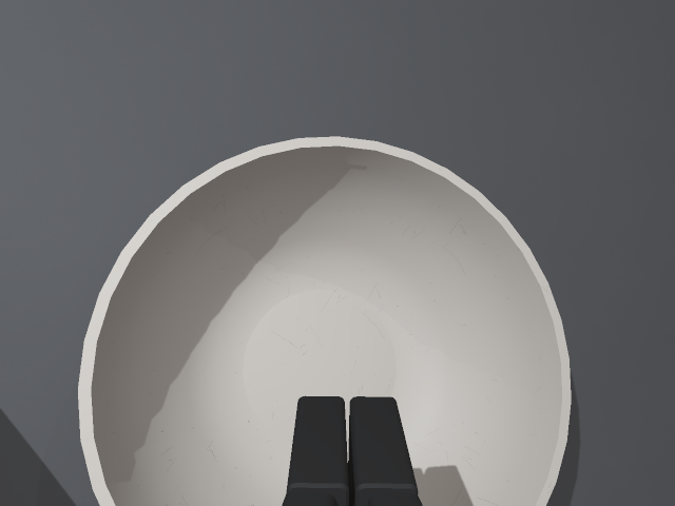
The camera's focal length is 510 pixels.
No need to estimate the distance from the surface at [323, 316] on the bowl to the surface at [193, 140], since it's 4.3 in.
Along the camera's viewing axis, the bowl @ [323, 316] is 9.8 in out.
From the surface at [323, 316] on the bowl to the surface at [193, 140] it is 4.3 in.
